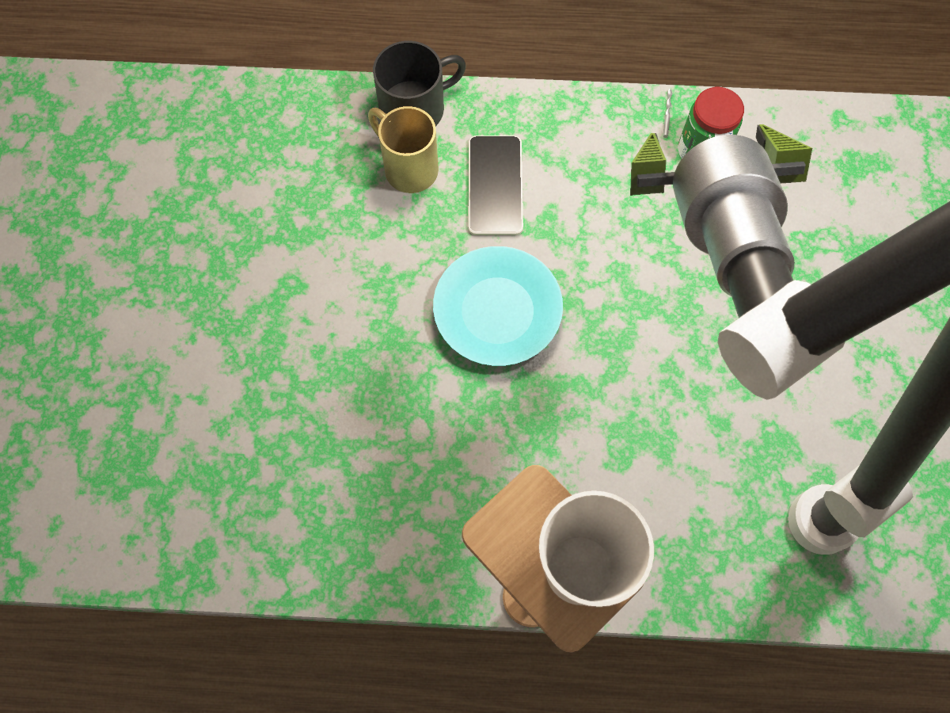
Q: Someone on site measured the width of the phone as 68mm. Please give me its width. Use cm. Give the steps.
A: Physical span ≈ 6.8 cm (from the question)
So the width is 6.8 cm.
